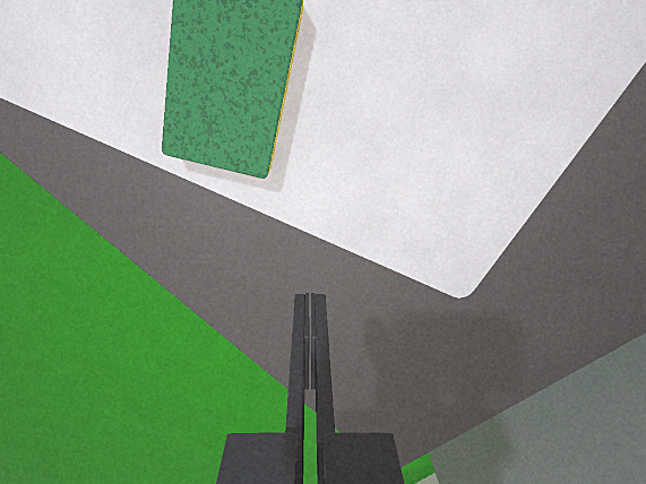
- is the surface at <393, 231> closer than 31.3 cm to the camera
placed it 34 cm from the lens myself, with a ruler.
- No.
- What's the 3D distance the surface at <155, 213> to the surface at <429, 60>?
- Roughly 26.1 cm.
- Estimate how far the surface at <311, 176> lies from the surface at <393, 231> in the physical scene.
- Roughly 9 cm.
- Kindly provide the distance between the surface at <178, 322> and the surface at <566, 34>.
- Roughly 149.6 cm.
